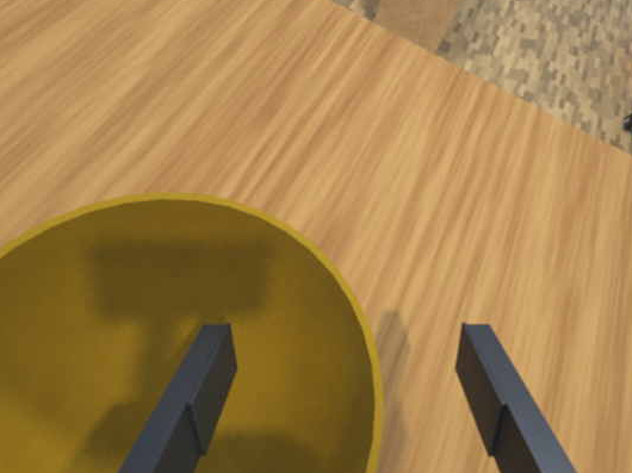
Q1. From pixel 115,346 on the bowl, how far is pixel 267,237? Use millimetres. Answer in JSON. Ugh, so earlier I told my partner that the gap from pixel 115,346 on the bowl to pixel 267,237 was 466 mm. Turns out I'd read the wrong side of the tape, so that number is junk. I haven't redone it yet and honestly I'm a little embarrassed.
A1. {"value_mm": 86}

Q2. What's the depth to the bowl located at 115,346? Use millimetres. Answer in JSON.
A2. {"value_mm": 169}

